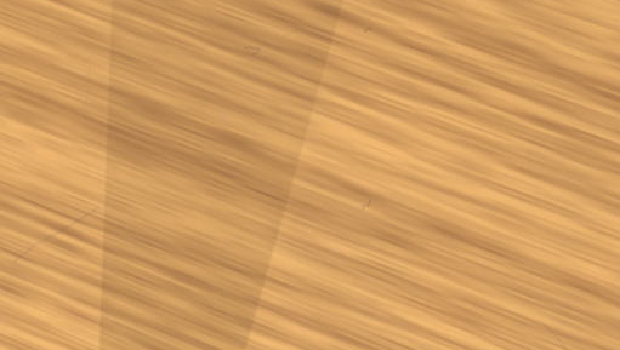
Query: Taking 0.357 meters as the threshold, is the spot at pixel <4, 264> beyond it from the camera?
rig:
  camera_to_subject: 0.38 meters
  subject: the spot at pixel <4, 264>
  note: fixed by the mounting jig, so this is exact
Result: Yes.
